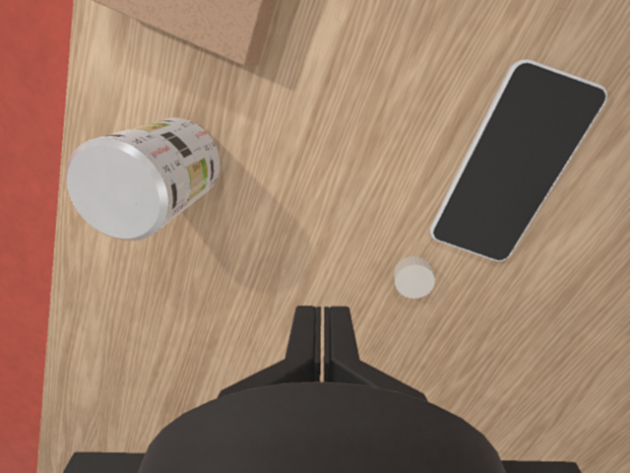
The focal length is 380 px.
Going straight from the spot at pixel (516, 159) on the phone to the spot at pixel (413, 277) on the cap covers 133mm.
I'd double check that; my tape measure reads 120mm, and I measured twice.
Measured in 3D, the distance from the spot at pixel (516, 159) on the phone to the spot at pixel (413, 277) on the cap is 120mm.
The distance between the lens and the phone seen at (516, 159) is 284mm.
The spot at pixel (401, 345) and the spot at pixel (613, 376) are 198mm apart.
